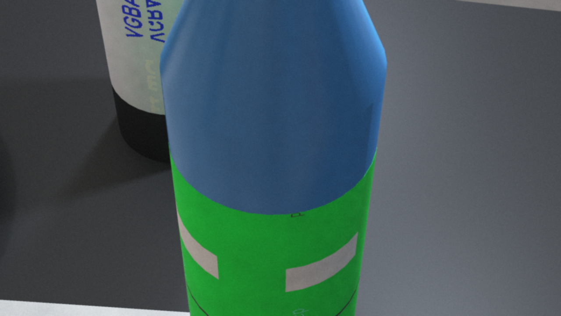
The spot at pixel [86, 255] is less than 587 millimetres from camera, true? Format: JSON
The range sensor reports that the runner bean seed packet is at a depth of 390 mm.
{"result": true}

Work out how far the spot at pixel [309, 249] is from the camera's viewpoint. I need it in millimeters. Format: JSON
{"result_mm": 317}

